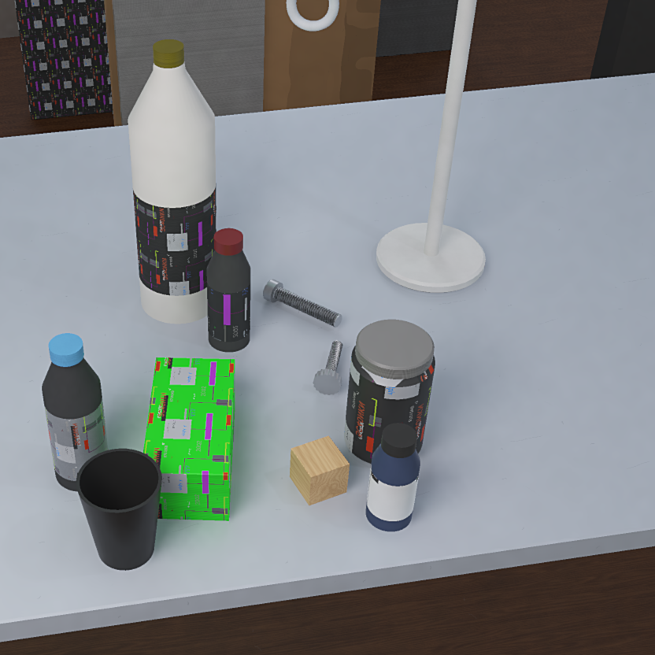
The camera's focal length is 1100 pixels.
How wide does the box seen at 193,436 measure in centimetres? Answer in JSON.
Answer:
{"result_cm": 8}
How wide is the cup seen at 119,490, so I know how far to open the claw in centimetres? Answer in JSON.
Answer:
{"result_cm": 6.4}
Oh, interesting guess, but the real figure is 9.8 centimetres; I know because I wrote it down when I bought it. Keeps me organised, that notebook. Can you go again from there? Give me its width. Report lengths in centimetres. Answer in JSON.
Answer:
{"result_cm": 9.8}
